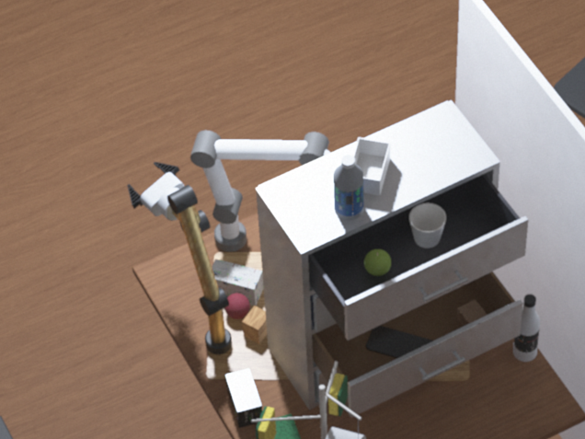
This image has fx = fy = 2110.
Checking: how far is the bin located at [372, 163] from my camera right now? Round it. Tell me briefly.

Somewhere near 16 ft.

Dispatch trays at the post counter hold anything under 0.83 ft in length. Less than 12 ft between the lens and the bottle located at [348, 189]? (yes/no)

No

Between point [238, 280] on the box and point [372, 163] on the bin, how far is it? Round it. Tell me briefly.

That's roughly 2 ft.

